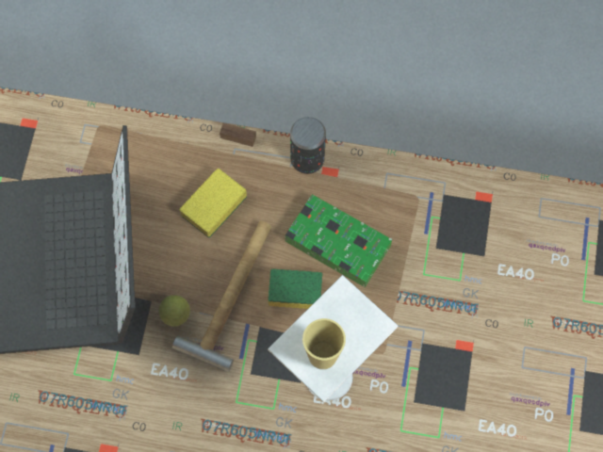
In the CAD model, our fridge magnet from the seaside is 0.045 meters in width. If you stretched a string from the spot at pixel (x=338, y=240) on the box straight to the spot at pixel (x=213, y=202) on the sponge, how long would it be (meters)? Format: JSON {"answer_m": 0.25}
